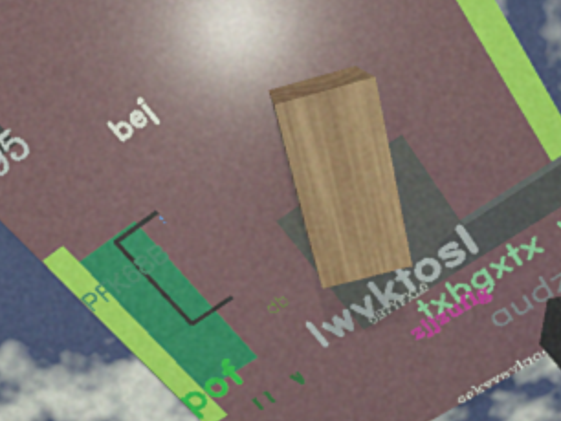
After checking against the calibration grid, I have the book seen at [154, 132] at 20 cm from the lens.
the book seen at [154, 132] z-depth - 20 cm.
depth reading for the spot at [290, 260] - 23 cm.
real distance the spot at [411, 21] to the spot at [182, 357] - 17 cm.
